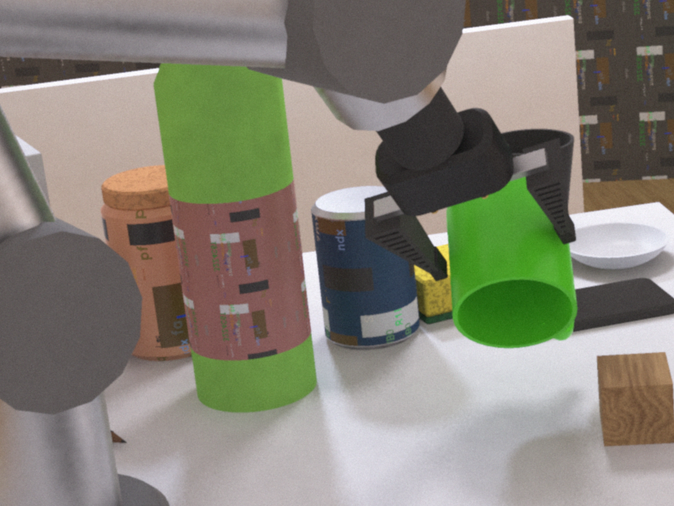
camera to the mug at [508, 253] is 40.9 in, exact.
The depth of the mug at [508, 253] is 40.9 in.
